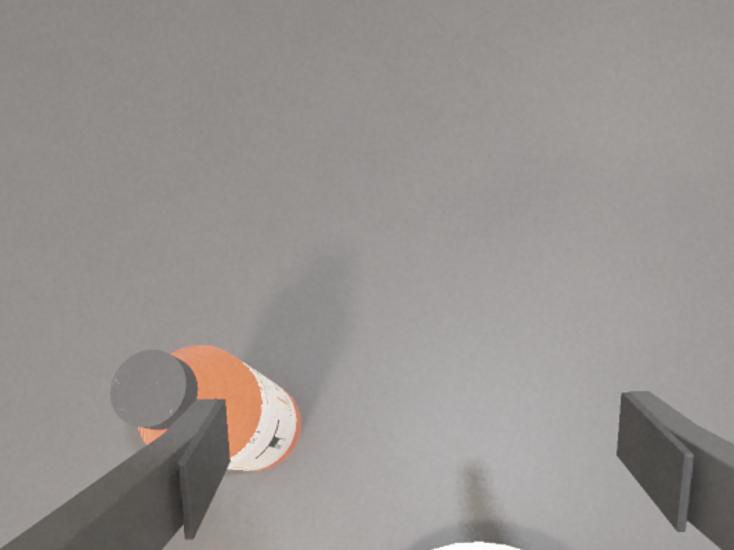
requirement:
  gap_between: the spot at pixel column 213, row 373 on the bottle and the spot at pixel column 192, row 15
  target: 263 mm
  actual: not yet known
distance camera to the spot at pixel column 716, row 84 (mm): 436
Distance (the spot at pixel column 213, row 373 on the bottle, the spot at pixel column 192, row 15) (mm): 357
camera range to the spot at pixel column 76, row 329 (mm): 418
